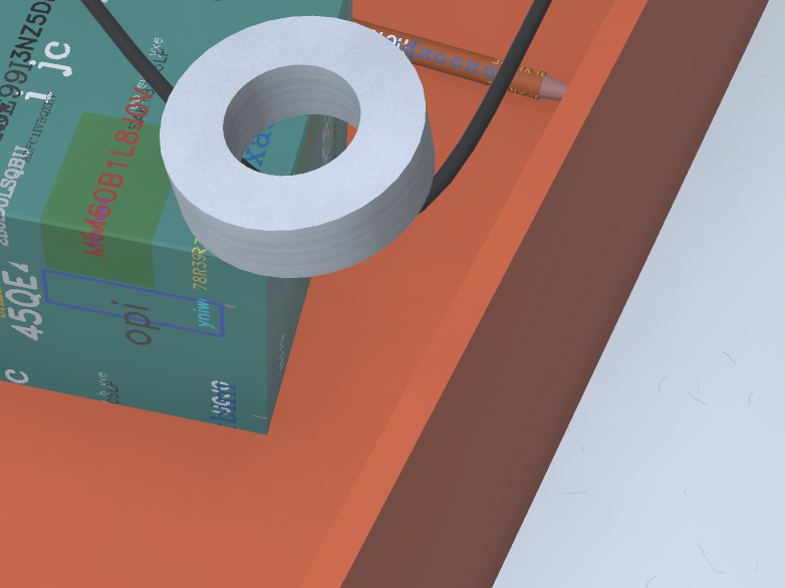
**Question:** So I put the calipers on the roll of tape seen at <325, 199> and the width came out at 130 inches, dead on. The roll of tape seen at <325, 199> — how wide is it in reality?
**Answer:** It looks closer to 2.4 inches, so I'd double-check that 130 inches.

